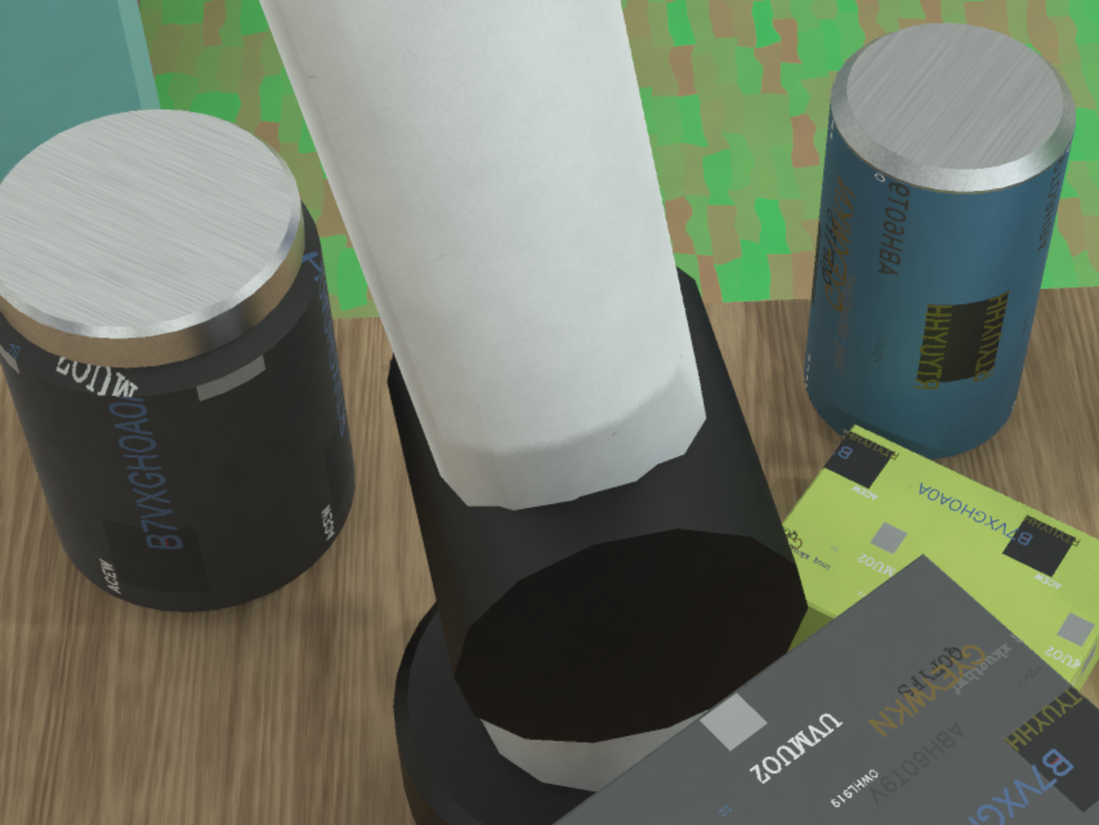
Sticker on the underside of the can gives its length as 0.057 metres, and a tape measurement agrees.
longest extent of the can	0.057 metres
